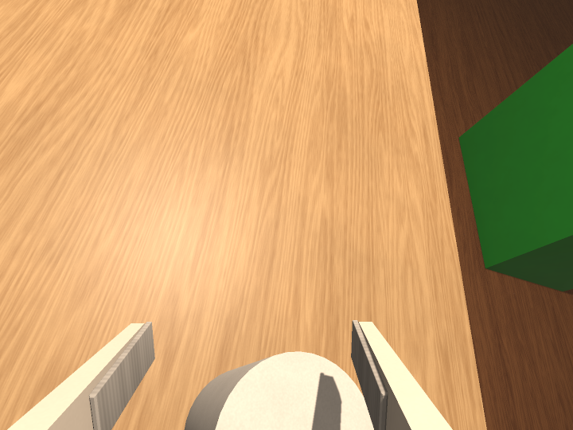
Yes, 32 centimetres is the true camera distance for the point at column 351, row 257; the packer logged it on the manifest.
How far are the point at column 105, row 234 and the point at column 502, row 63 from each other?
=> 361.7 centimetres
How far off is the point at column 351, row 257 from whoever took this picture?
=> 32 centimetres
